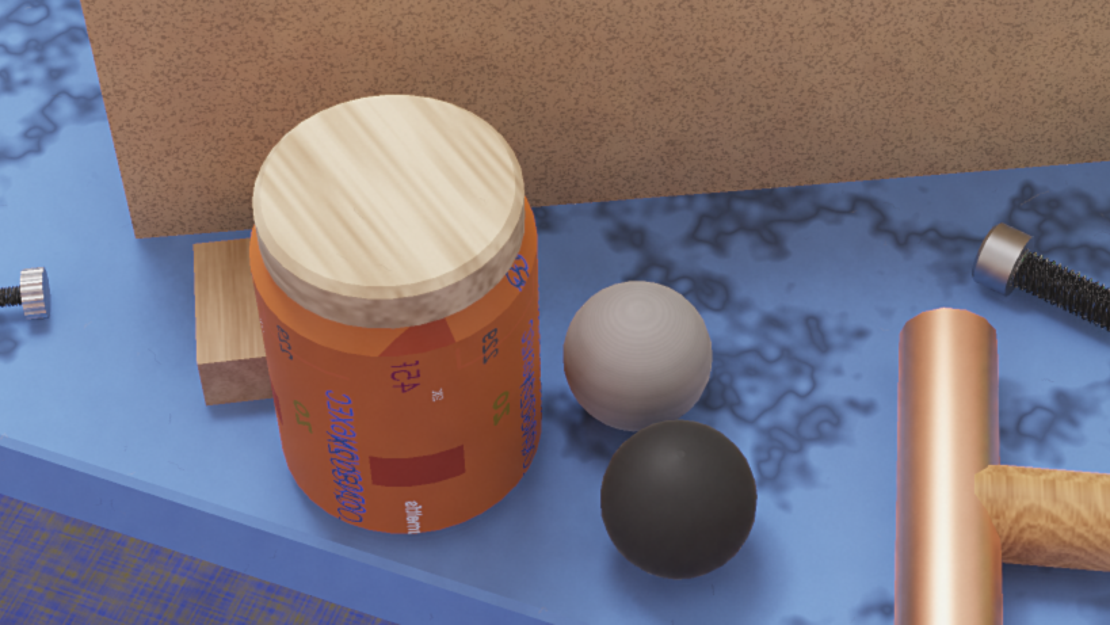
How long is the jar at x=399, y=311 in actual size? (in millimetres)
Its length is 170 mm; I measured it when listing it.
170 mm
